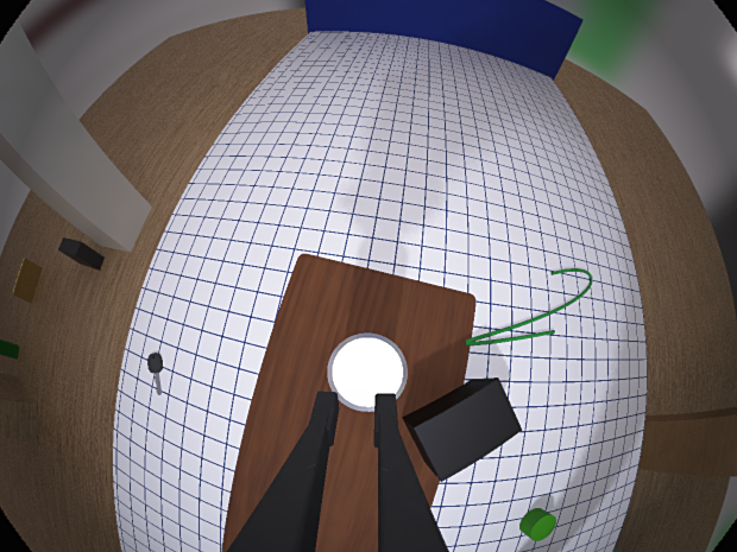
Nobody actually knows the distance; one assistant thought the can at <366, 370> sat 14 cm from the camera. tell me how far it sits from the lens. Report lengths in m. 0.167 m
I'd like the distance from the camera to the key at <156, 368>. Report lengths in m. 0.274 m
